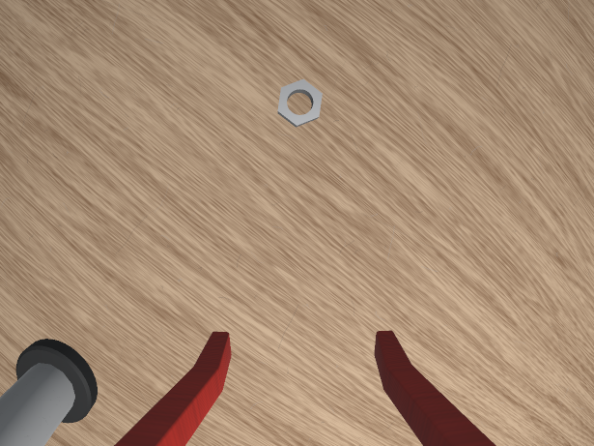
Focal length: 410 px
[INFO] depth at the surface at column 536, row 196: 33.9cm
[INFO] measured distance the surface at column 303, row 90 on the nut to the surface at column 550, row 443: 50.4cm
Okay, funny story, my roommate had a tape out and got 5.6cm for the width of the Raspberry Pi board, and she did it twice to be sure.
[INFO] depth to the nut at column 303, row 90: 30.2cm
